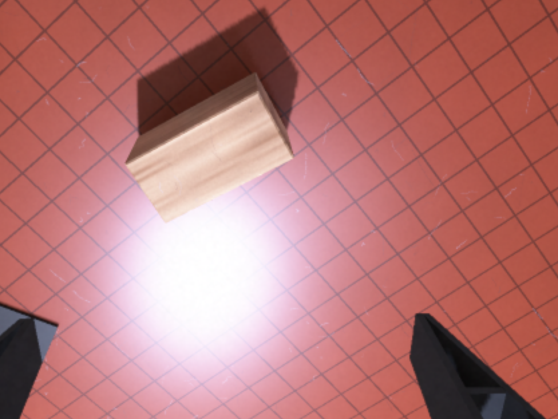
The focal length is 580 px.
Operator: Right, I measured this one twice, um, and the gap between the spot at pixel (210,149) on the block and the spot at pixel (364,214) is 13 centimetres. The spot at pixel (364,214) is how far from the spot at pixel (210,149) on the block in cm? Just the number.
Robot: 13
